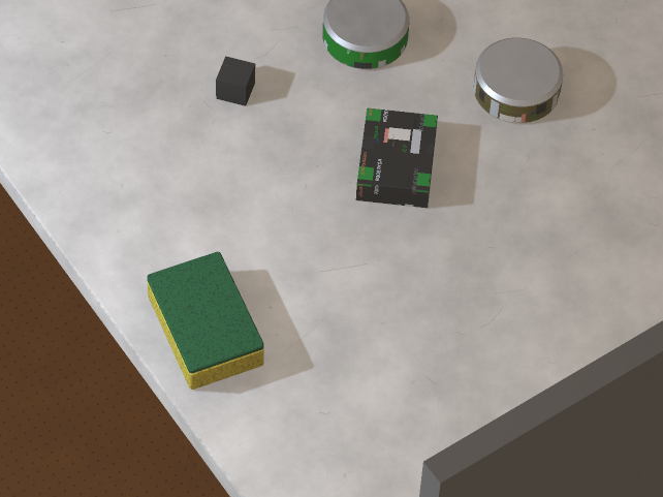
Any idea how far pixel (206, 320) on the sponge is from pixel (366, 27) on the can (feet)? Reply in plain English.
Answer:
In the real scene, pixel (206, 320) on the sponge and pixel (366, 27) on the can are separated by 1.2 ft, point to point.
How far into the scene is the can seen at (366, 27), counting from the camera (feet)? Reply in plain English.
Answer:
Along the camera's viewing axis, the can seen at (366, 27) is 7.9 ft out.
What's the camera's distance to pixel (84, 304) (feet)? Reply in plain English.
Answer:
Seen from the camera, pixel (84, 304) lies at a depth of 10.6 ft.
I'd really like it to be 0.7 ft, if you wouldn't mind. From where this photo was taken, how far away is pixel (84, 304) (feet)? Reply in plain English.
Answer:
The range from the camera to pixel (84, 304) is 10.6 ft.
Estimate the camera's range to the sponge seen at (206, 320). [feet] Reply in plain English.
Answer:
The distance from the camera to the sponge seen at (206, 320) is 7.3 ft.
